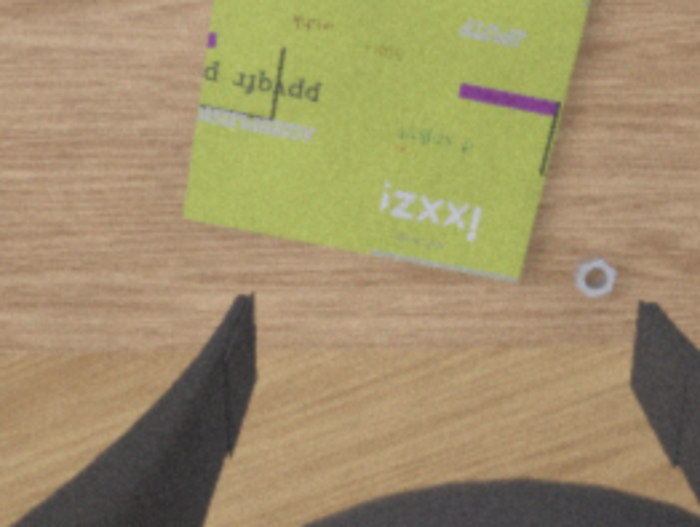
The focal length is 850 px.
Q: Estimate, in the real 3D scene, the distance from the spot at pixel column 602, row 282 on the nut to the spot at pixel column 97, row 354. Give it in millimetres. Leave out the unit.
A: 238
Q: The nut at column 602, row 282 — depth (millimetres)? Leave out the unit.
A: 384
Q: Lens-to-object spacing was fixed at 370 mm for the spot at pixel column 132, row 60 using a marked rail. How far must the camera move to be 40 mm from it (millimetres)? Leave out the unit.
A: 330
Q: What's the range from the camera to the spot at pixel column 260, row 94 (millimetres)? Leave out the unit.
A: 360
